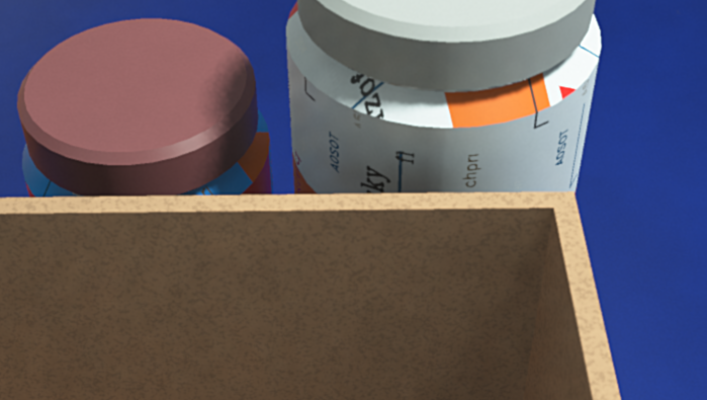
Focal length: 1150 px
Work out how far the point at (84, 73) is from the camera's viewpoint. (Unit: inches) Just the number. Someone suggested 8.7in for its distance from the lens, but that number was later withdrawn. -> 10.7
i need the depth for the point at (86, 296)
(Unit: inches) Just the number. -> 9
